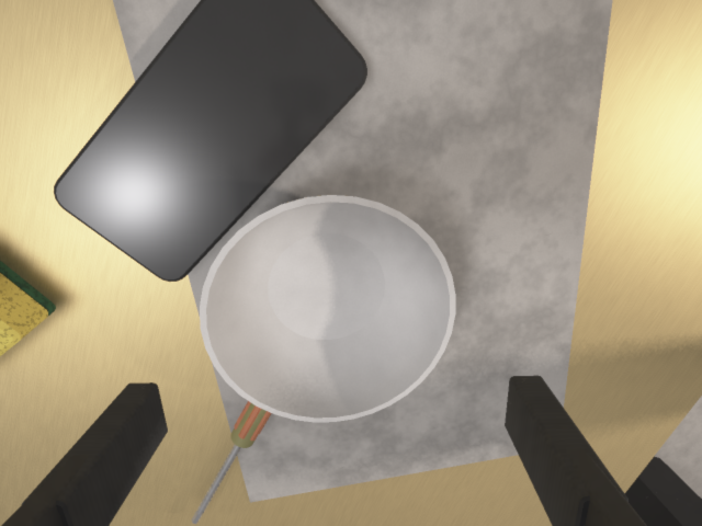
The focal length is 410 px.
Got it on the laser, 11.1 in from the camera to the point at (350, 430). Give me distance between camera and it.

11.1 in

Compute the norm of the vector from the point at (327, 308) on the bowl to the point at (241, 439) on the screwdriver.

3.9 in

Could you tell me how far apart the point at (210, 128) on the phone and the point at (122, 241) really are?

2.9 in

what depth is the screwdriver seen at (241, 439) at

10 in

